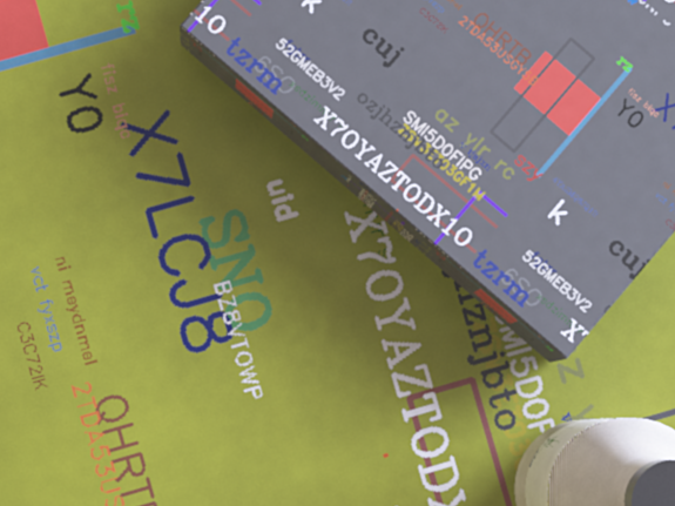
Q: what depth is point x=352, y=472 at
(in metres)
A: 1.194 m
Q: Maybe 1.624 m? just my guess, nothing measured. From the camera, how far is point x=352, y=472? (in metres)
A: 1.194 m
